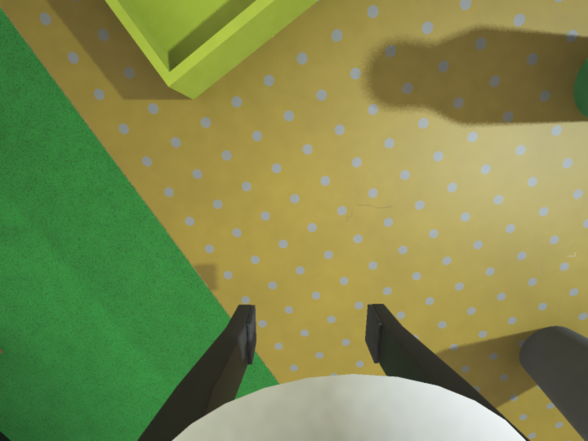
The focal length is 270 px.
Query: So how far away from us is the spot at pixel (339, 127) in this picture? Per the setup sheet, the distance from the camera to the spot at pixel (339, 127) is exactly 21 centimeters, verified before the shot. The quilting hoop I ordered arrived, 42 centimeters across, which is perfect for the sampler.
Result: 21 centimeters
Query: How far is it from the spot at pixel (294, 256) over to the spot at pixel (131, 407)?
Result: 148.1 centimeters
